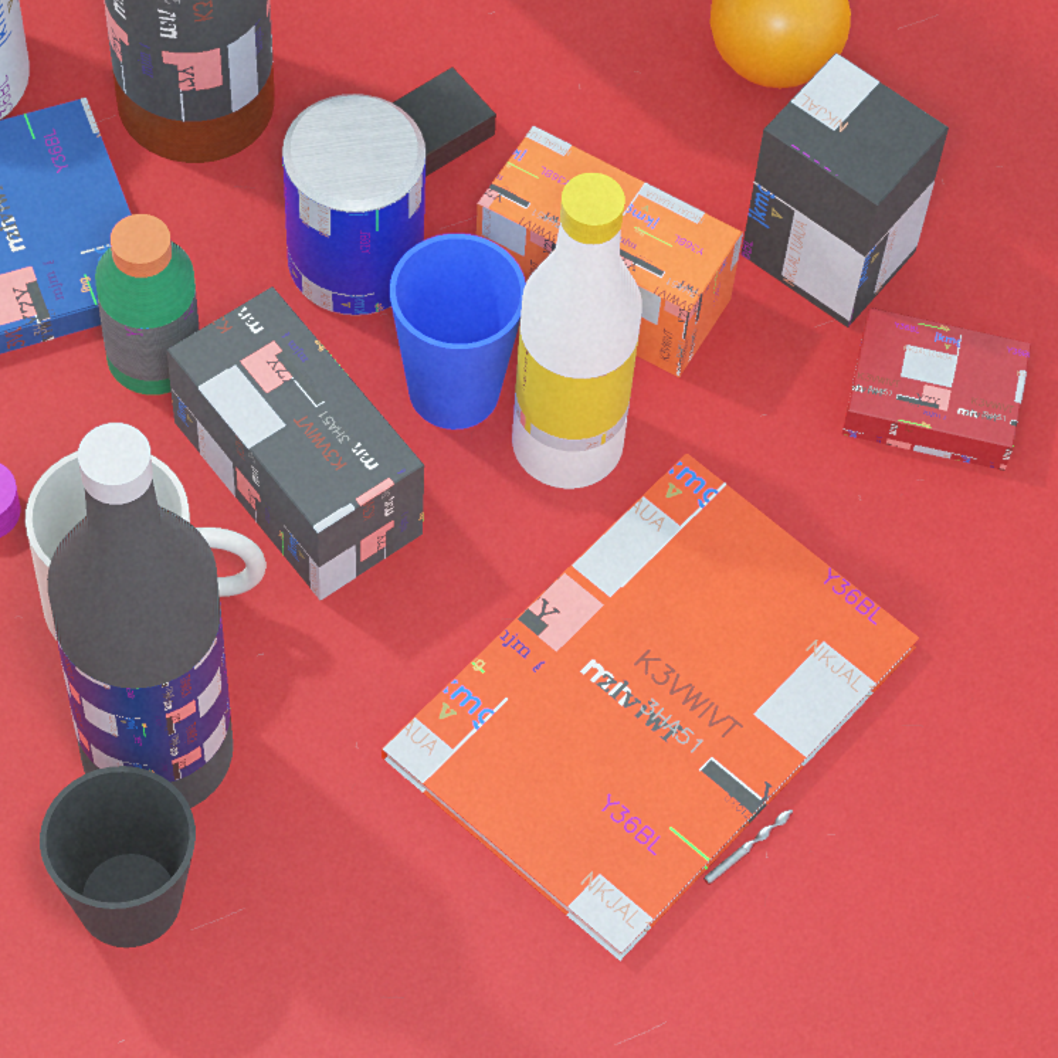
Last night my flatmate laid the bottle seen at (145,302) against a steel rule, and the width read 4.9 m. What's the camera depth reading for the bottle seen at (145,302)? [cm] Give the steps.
4.9 m can't be right, so I'll go by the picture.
True size ≈ 4.9 cm
Opposite edges: (100, 309), (195, 299)
Size in the image = sqrt((195 - 100)^2 + (309 - 299)^2) = 96 px
Focal length ≈ 3190 px
Distance = focal length * true size / size in the image = 3190 * 4.9 / 96 = 162.8 cm
